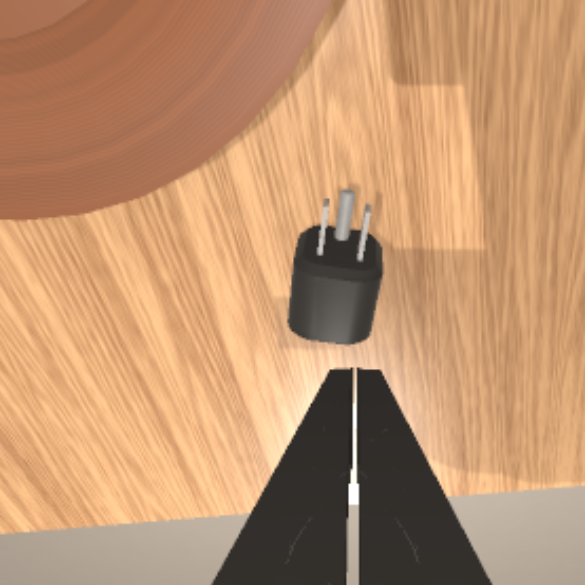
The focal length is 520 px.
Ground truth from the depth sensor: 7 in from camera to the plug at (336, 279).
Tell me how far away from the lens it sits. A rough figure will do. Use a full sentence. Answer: The depth of the plug at (336, 279) is 7 in.
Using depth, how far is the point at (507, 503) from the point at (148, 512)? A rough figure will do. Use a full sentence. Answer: A straight line from the point at (507, 503) to the point at (148, 512) would be 63 in long.
